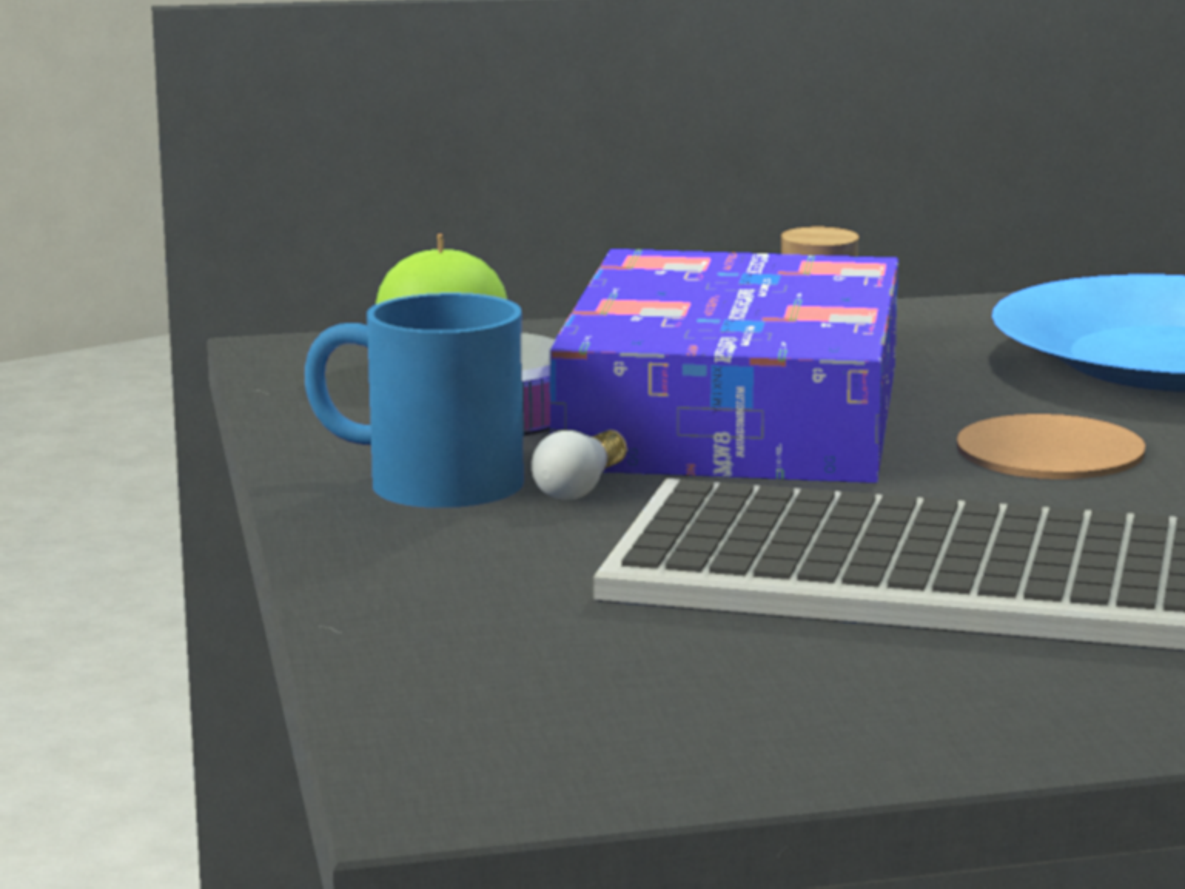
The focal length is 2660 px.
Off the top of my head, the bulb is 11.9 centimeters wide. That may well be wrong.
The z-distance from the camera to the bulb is 123.8 centimeters.
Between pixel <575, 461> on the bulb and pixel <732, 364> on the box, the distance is 9.3 centimeters.
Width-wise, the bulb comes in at 2.9 centimeters.
